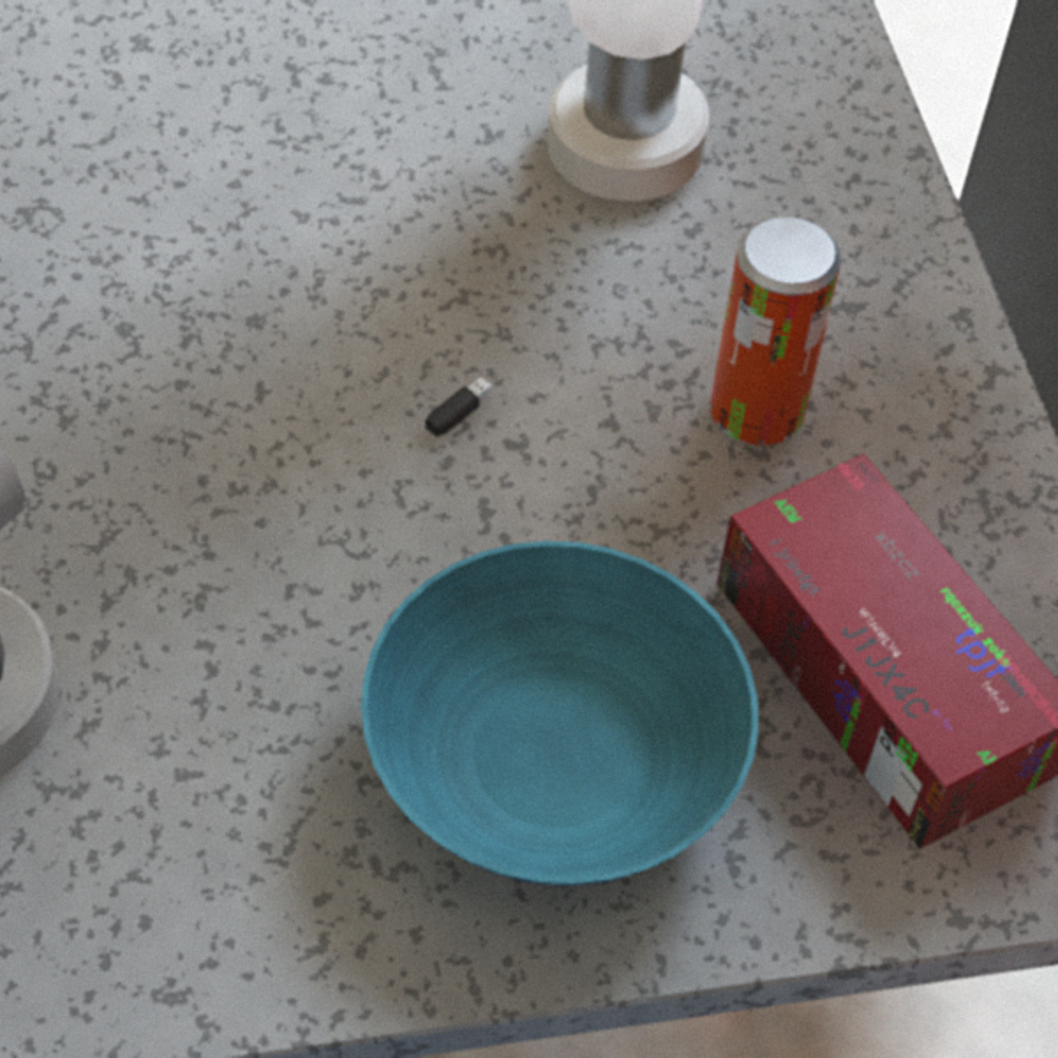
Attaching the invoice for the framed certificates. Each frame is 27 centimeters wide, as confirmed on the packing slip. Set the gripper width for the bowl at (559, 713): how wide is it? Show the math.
Distance ≈ 103.4 cm
Opposite edges: (362, 714), (757, 714)
Size in the image = 757 - 362 = 395 px
Focal length ≈ 2150 px
Actual size = distance × size in the image / focal length = 103.4 × 395 / 2150 = 19.0 cm
